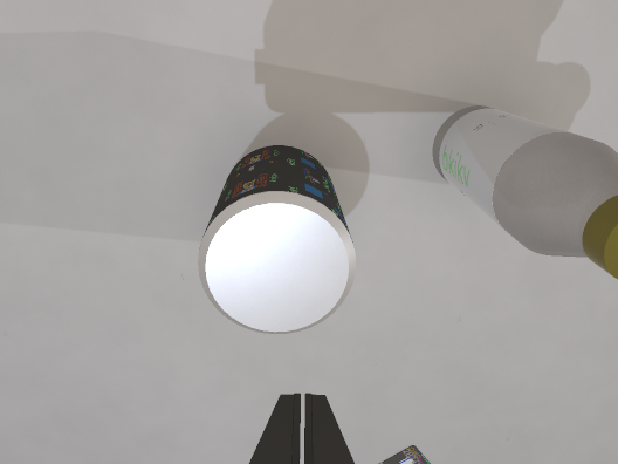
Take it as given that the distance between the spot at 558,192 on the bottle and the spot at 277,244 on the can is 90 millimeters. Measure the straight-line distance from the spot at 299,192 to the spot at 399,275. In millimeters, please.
approx. 123 millimeters
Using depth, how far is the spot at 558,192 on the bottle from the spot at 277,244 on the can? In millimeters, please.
90 millimeters
